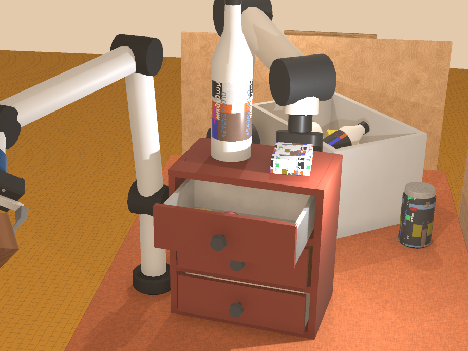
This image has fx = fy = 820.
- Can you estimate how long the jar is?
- It's about 0.15 metres long.
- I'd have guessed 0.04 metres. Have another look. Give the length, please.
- Around 0.15 metres, longest side.
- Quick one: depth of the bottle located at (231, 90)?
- Depth: 1.47 metres.
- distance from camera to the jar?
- The depth is 1.82 metres.
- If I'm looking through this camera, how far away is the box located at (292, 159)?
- The box located at (292, 159) sits about 1.46 metres away.
